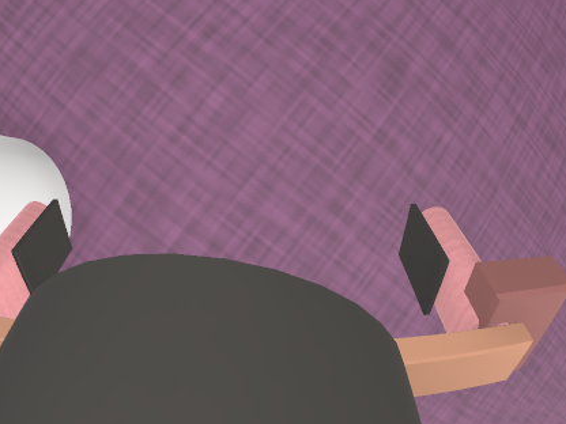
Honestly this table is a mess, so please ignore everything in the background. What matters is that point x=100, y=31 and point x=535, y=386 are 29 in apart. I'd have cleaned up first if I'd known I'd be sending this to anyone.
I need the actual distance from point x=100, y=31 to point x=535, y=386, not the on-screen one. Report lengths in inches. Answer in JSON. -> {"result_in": 29}
